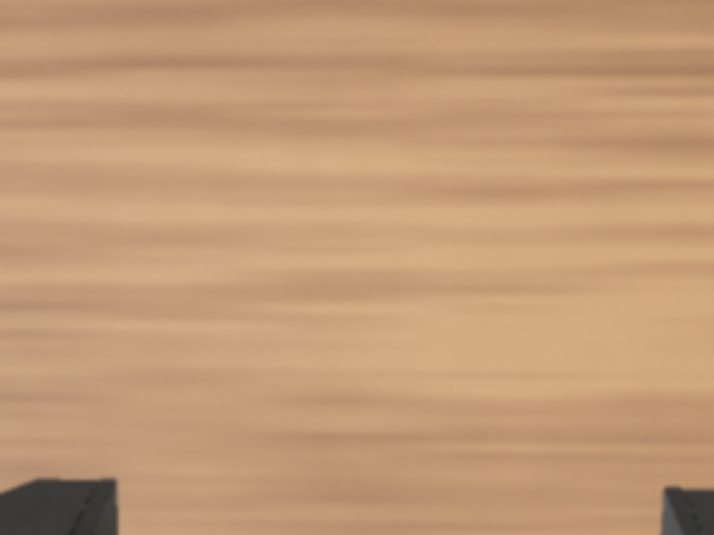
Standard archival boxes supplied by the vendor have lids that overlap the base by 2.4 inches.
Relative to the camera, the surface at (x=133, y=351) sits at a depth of 10.4 inches.
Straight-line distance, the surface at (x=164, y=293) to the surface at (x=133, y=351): 0.5 inches.
